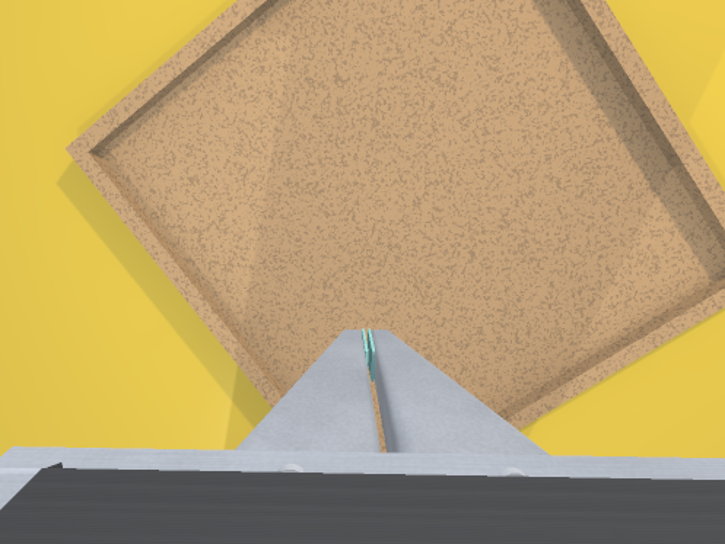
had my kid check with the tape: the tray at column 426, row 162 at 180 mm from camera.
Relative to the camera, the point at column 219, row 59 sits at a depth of 167 mm.
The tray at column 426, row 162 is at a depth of 180 mm.
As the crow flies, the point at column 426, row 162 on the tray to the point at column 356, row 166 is 31 mm.
